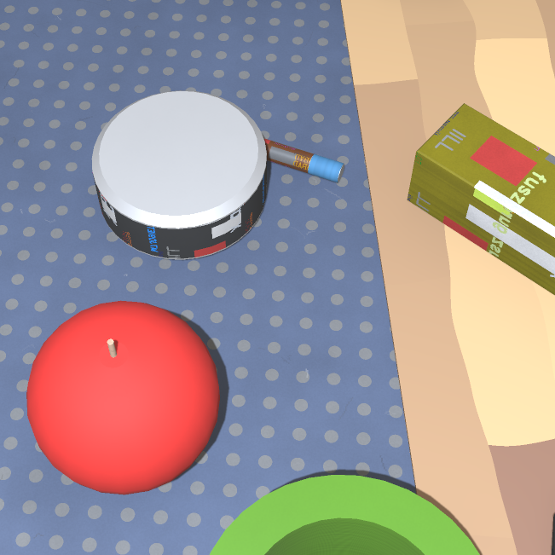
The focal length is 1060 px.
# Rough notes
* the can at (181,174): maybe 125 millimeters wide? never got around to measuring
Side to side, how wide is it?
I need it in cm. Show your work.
Distance from the camera ≈ 50.8 cm
Endpoints: (93, 175), (266, 175)
Size in pixels = 266 − 93 = 173 px
Physical size = distance from the camera × size in pixels / focal length = 50.8 × 173 / 1060 = 8.3 cm
